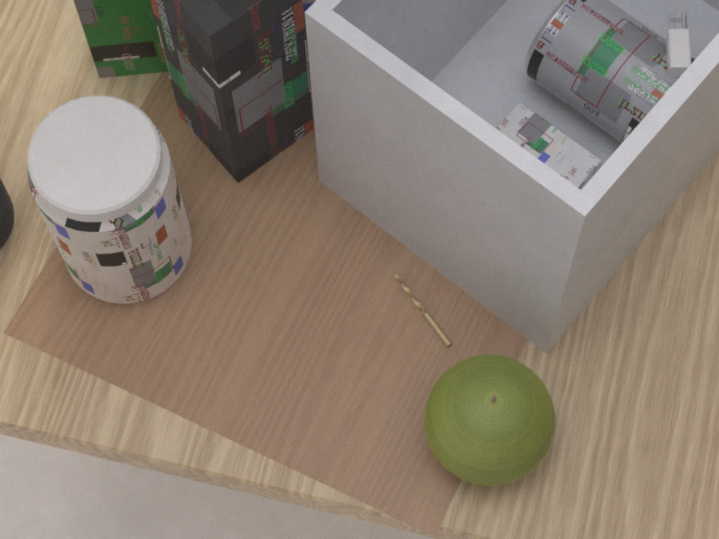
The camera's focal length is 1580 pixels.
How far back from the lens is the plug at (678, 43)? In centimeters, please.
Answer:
Approx. 104cm
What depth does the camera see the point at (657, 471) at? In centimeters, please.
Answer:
Approx. 102cm
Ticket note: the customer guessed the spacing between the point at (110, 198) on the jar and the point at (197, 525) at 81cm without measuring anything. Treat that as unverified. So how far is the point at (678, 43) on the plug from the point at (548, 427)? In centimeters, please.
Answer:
Approx. 27cm
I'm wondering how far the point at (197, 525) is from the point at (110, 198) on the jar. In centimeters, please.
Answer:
Approx. 78cm
